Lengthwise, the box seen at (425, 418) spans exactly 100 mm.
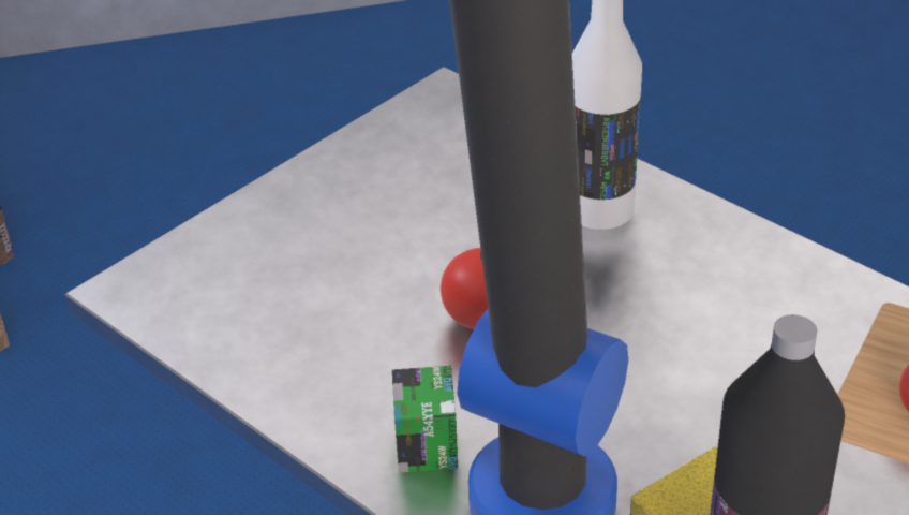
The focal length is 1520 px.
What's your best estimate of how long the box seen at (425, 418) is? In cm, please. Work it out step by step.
Real span = 10.0 cm (from the question)
There's nothing to calculate: the length is 10.0 cm.
